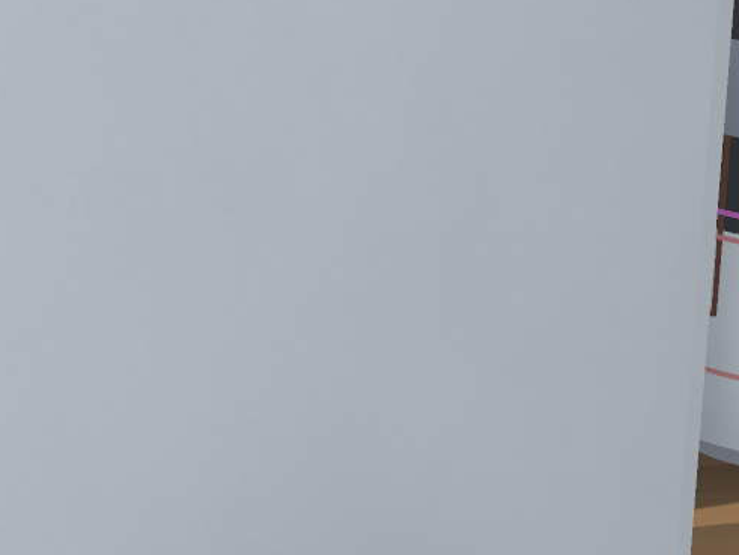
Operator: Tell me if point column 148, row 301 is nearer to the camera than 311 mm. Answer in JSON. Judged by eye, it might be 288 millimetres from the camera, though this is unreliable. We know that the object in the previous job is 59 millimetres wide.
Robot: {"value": true}
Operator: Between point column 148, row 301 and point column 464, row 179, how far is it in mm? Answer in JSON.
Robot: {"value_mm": 40}
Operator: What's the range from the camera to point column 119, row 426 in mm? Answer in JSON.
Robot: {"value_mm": 196}
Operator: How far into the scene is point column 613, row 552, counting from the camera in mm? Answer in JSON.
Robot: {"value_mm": 248}
